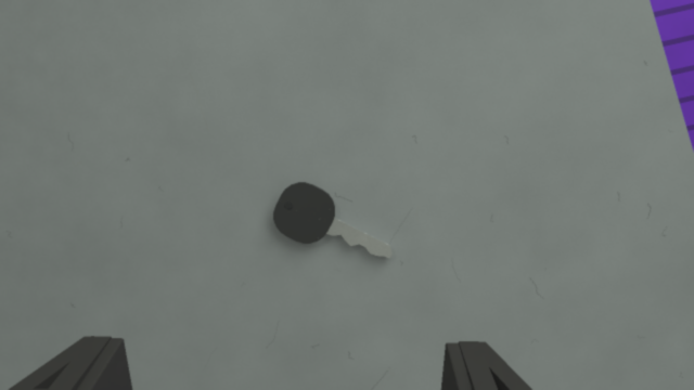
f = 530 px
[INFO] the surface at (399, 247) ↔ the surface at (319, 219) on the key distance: 4.1 cm
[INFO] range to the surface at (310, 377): 26.6 cm
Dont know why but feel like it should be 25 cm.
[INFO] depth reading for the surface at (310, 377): 26.6 cm
